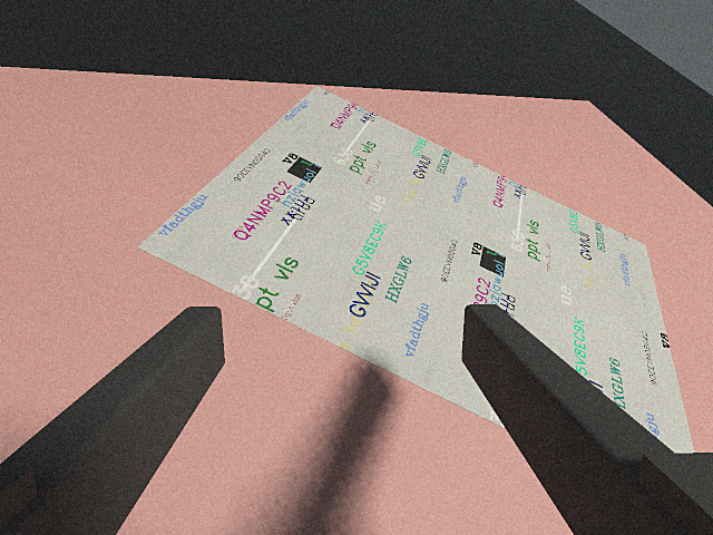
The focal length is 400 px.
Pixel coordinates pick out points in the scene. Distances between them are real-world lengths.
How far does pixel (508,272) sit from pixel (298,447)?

Estimated: 169 millimetres.

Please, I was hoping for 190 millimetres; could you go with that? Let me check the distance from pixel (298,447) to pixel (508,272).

It's about 169 millimetres.

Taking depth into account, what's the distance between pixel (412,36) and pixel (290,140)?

That's roughly 2441 millimetres.

